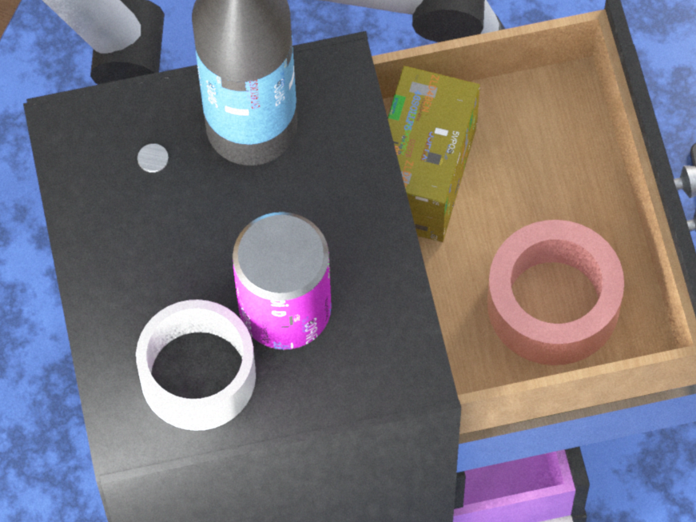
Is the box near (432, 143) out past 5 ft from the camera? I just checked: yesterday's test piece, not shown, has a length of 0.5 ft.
Yes
